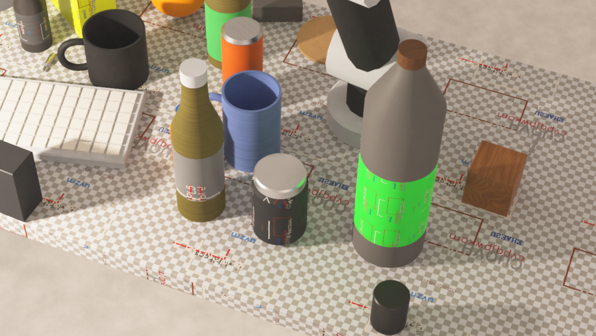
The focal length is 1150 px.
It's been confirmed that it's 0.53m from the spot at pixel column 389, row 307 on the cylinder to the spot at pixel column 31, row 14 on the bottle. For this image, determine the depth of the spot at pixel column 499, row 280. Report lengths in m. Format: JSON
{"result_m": 1.11}

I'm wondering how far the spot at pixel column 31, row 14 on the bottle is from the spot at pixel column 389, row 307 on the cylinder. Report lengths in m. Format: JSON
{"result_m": 0.53}

